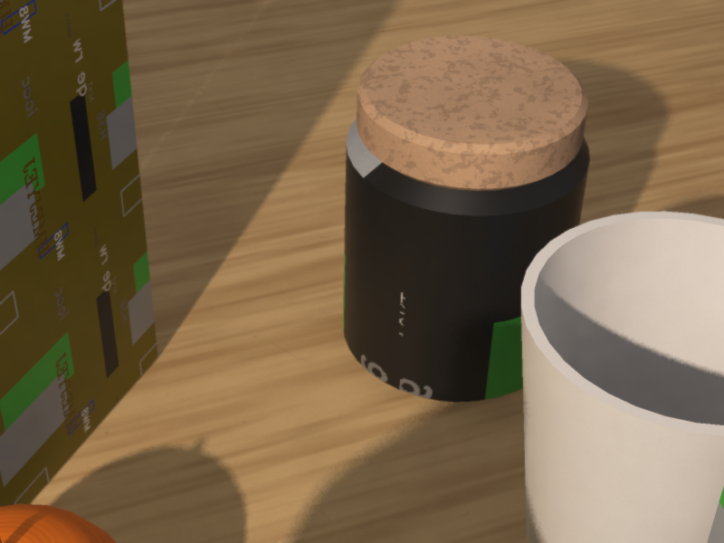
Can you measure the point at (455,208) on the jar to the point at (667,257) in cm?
6.1 centimeters.
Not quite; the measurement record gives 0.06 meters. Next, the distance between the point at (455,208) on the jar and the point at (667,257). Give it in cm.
6 centimeters.
